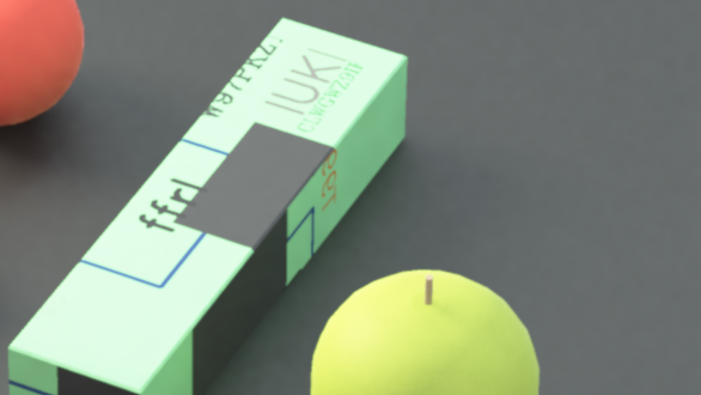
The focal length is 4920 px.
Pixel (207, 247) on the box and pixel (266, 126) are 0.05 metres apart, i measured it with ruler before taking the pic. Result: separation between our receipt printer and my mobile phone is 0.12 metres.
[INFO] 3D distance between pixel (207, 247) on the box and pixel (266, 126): 0.05 metres
